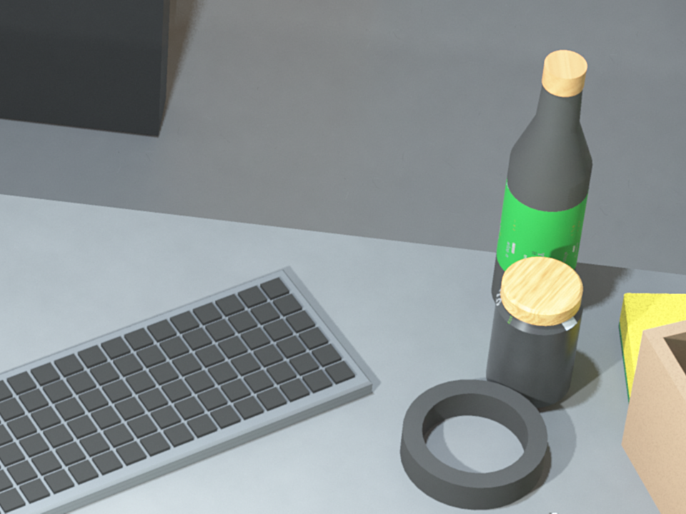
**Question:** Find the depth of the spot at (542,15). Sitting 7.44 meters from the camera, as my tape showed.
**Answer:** According to the information above, 7.44 meters.

